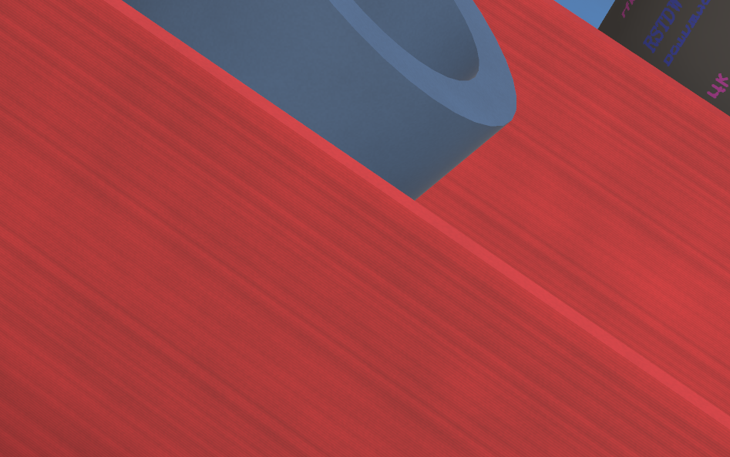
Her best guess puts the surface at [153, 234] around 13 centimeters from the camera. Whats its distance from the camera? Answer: 61 centimeters
